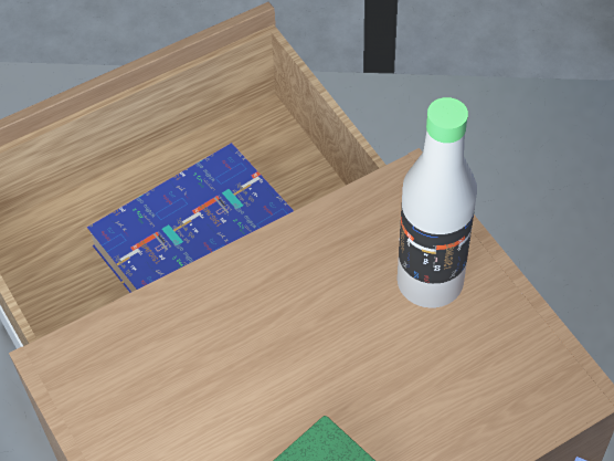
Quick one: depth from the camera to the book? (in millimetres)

Approximately 1306mm.

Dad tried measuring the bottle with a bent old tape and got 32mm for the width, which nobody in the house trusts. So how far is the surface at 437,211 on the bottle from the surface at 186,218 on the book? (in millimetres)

Approximately 380mm.

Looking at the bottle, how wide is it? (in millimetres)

Approximately 57mm.

